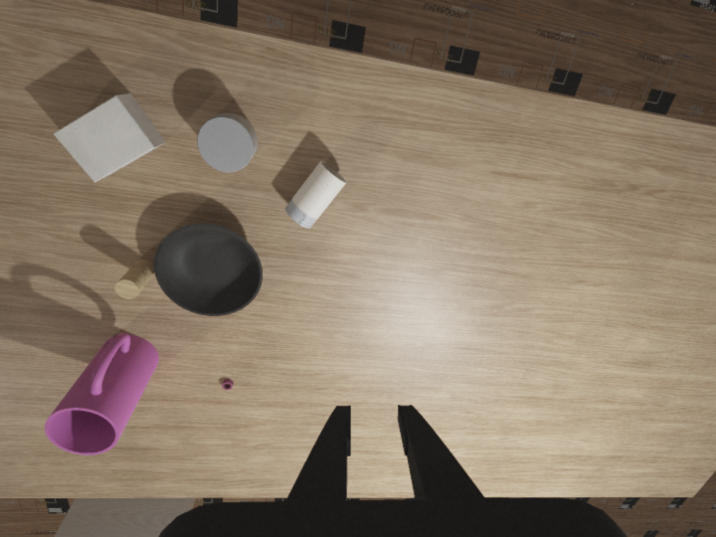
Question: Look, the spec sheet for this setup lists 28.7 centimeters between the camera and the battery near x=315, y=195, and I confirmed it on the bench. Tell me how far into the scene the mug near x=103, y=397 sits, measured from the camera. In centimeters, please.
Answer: 28.9

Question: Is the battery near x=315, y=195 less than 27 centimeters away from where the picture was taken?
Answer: nope

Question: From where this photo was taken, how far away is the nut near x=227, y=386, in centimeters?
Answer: 38.8

